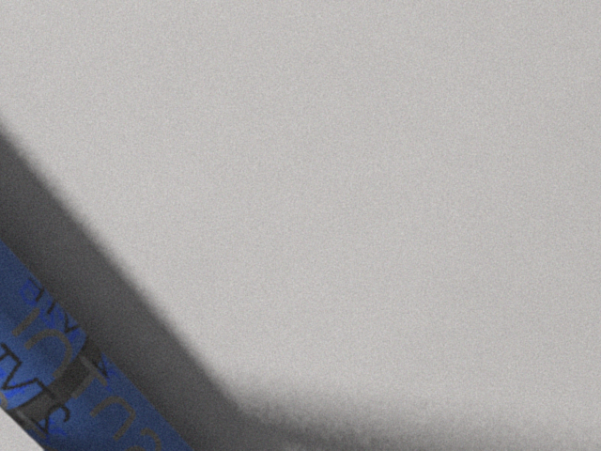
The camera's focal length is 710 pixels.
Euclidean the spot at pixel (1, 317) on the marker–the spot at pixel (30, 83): 29 mm.
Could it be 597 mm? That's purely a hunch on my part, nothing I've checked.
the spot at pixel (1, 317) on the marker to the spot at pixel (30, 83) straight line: 29 mm.
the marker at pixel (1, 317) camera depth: 87 mm.
